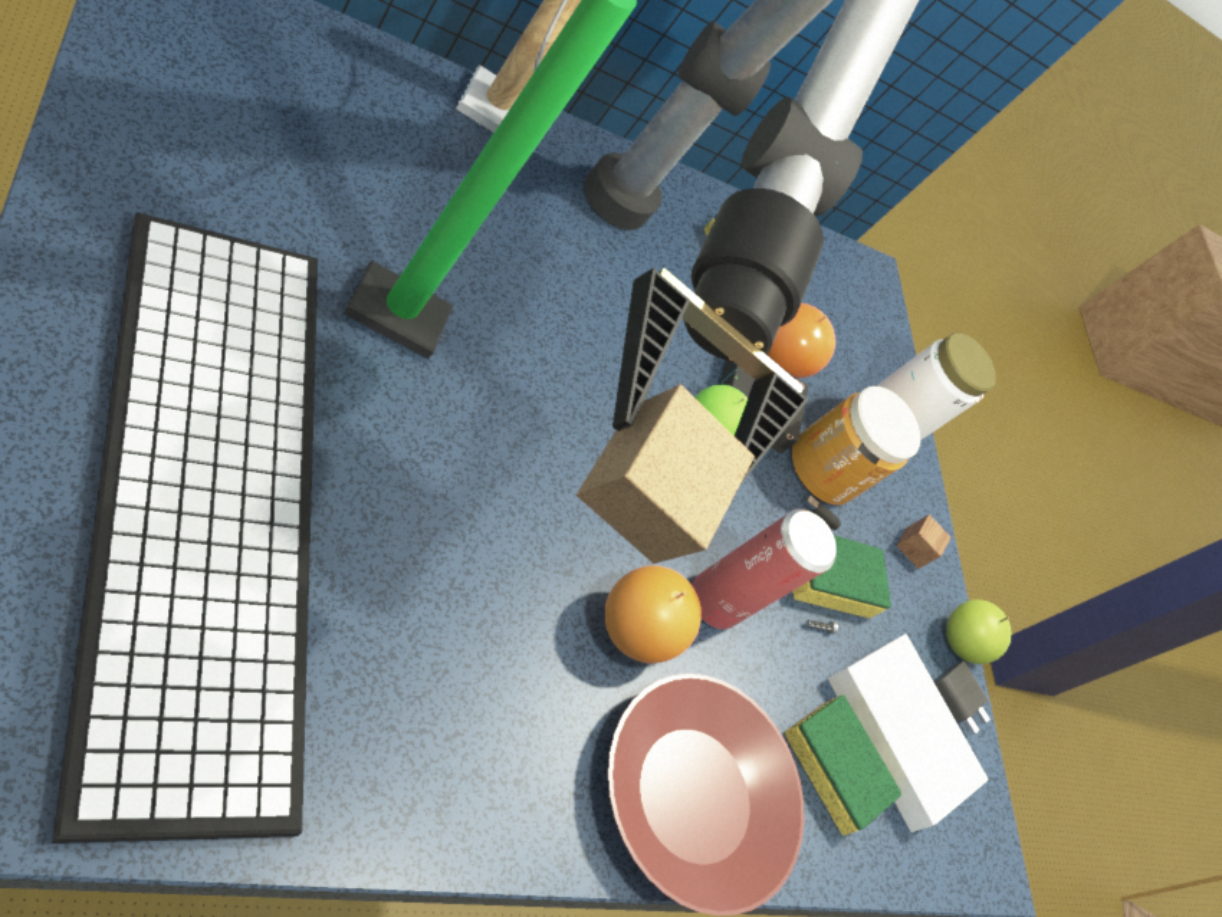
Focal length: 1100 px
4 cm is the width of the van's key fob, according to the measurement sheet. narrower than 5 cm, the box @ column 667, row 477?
No.
